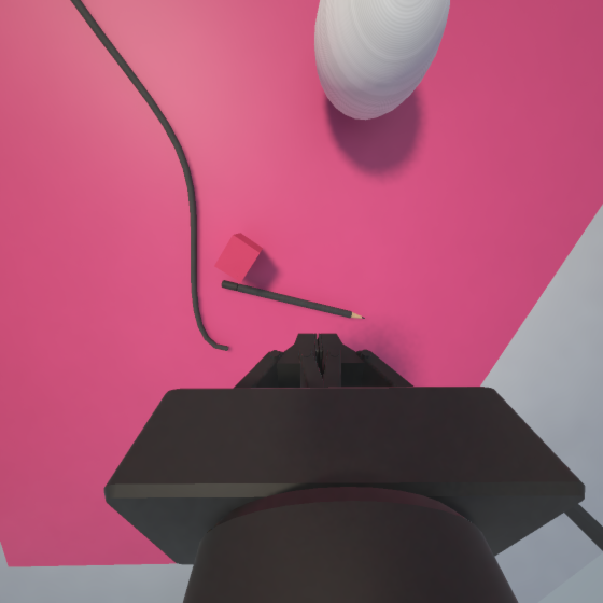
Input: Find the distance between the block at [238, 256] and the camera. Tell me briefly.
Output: It's 14.7 cm away.
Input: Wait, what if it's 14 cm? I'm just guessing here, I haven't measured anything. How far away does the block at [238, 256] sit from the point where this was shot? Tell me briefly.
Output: Looks like 14.7 cm.
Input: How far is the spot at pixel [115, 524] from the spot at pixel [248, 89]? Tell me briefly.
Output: Estimated: 51.2 cm.
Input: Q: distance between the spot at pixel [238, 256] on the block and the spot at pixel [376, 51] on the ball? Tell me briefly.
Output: It's about 12.6 cm.
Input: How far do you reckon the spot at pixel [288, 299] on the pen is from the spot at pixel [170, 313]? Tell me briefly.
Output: Straight line: 10.7 cm.
